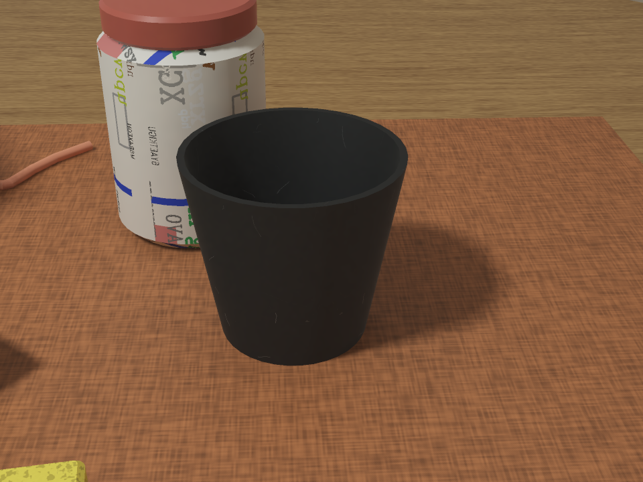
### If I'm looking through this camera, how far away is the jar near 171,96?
387 mm

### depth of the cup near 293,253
317 mm

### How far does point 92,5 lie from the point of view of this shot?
3100 mm

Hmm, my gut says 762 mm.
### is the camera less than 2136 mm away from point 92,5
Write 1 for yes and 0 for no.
0

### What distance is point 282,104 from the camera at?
2327 mm

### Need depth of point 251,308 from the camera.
340 mm

